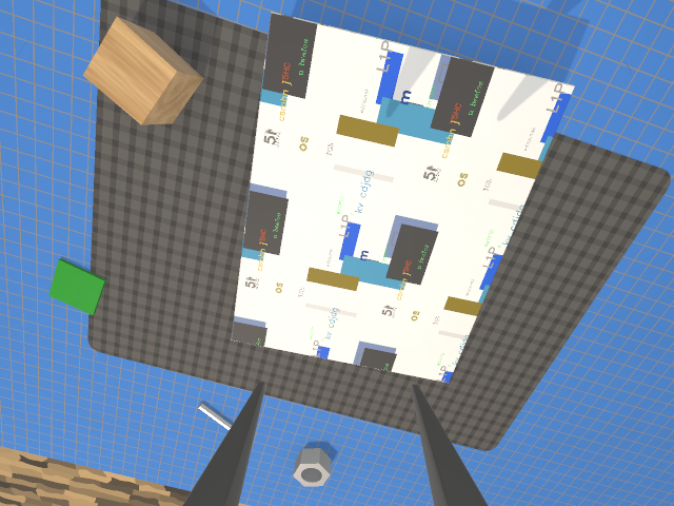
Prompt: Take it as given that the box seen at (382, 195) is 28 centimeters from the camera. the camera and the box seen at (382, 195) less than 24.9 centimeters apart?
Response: no

